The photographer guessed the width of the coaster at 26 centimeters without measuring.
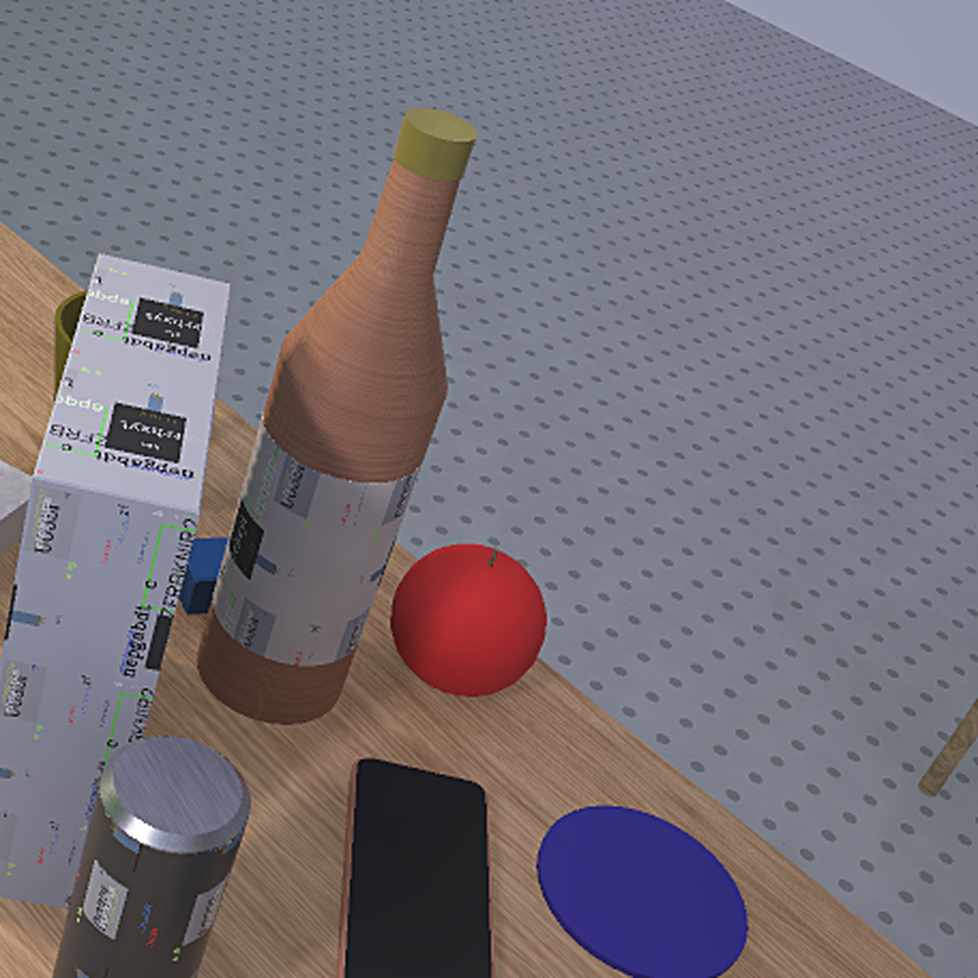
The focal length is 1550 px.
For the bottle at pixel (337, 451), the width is 7 centimeters.
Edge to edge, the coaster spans 10 centimeters.
